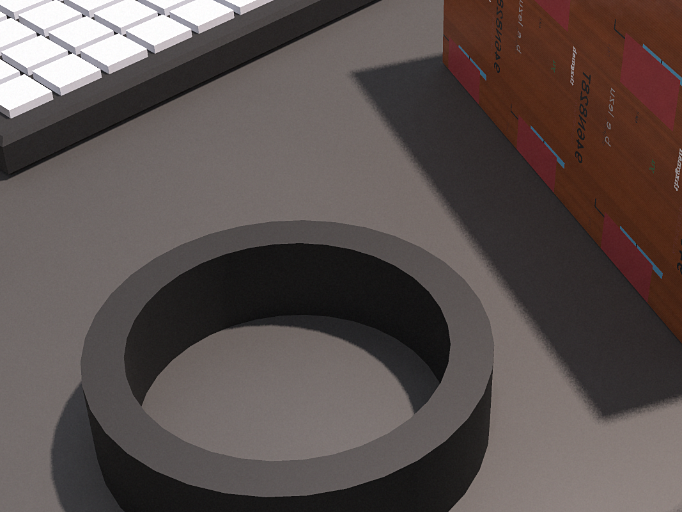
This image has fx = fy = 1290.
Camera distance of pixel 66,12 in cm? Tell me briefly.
Close to 45.5cm.

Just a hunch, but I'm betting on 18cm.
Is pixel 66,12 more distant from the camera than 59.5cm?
No

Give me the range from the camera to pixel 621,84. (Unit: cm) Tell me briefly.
Approximately 33.1cm.

